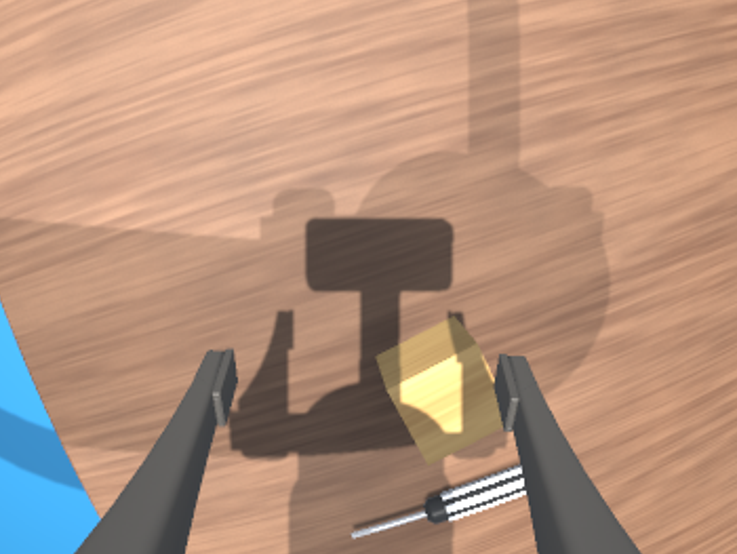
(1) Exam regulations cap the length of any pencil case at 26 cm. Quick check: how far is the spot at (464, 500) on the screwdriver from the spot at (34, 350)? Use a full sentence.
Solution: In the real scene, the spot at (464, 500) on the screwdriver and the spot at (34, 350) are separated by 21.8 cm, point to point.
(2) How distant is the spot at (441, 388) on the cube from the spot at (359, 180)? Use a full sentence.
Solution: From the spot at (441, 388) on the cube to the spot at (359, 180) it is 9.4 cm.
